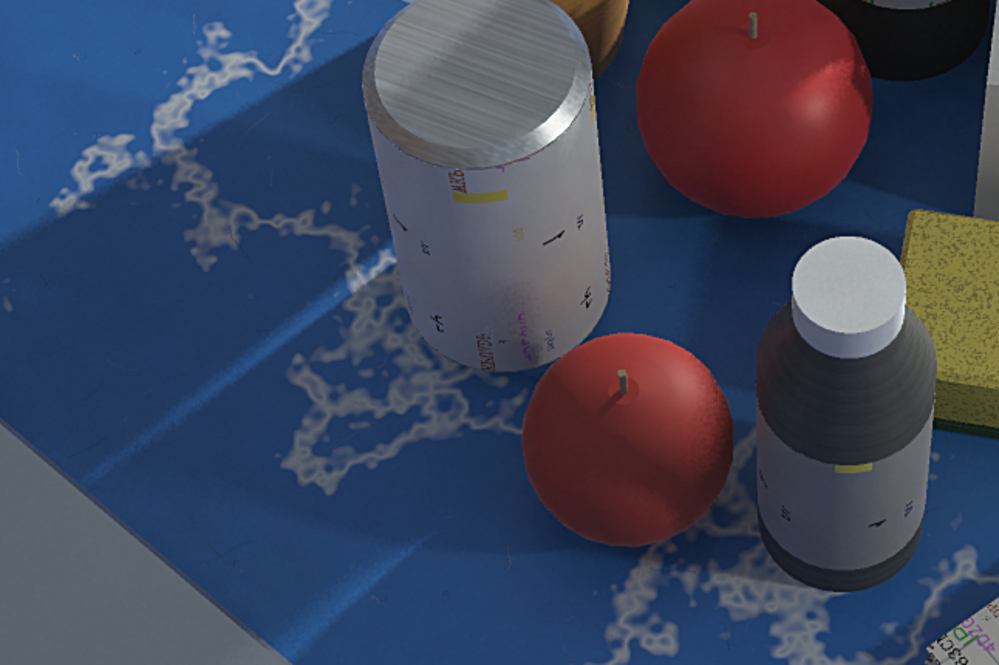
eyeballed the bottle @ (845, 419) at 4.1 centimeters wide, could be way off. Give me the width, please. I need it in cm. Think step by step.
Distance ≈ 77.3 cm
Edge pixels: (756, 414), (933, 414)
Apparent size = 933 − 756 = 177 px
Focal length ≈ 2810 px
Actual size = distance × apparent size / focal length = 77.3 × 177 / 2810 = 4.9 cm
